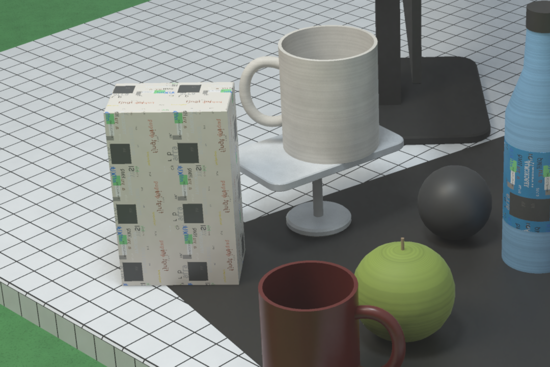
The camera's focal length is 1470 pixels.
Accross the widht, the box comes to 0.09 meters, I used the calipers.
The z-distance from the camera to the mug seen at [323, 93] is 1.04 meters.
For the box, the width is 0.09 meters.
